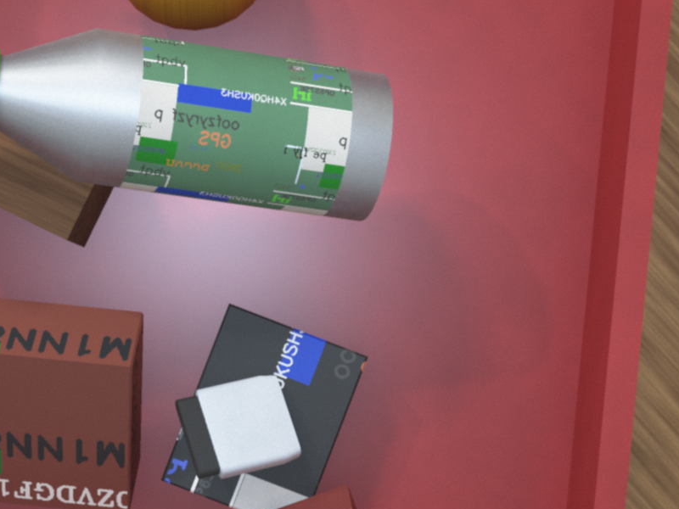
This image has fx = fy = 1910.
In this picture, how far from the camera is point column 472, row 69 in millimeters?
759
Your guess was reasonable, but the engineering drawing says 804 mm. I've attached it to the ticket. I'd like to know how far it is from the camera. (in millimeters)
804
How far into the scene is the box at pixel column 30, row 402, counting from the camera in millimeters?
735
